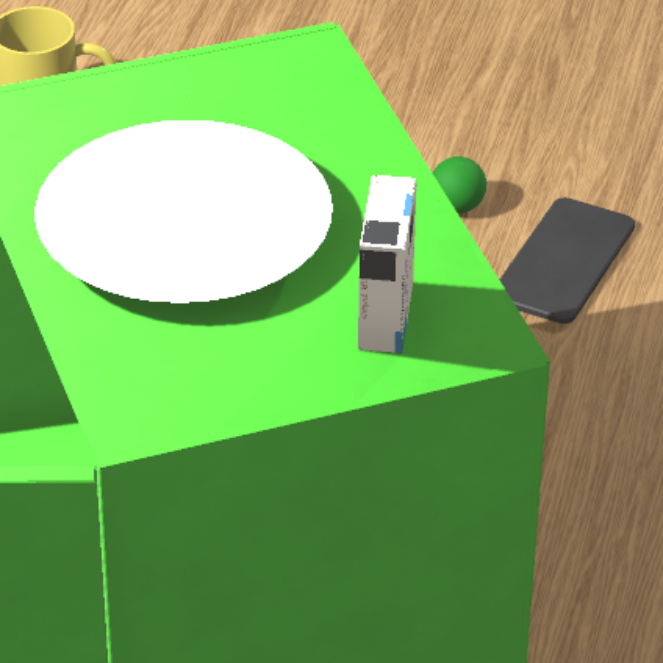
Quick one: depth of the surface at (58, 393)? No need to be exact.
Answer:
Roughly 2.1 m from the viewpoint.
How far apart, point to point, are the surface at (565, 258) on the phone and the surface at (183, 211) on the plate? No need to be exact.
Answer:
The distance is about 0.5 m.
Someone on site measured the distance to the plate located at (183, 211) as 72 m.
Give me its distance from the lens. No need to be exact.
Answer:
That 72 m doesn't fit this picture. I'd estimate 1.8 m.
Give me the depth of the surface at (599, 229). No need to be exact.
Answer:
Depth: 2.3 m.
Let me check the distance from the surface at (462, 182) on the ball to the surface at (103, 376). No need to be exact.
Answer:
Roughly 0.7 m in a straight line.
